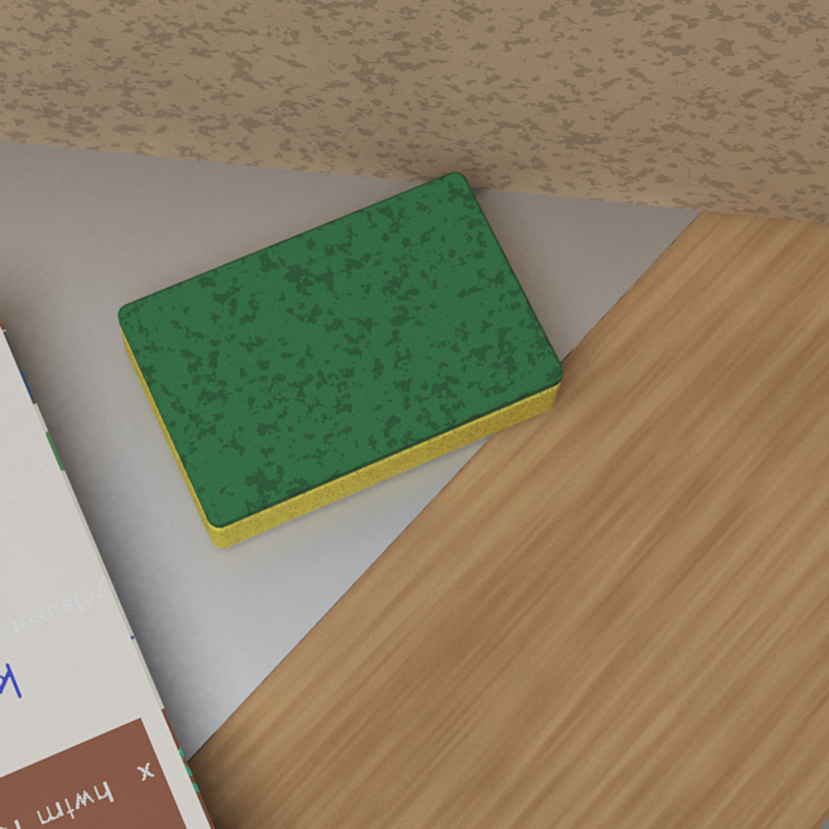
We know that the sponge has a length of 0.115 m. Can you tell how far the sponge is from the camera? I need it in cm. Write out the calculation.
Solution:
Real span = 11.5 cm (your figure)
Opposite edges: (163, 431), (517, 279)
Span in pixels = √((517 - 163)² + (431 - 279)²) = 385 px
Focal length ≈ 2260 px
Depth = focal length · real span / span in pixels = 2260 · 11.5 / 385 = 67.5 cm
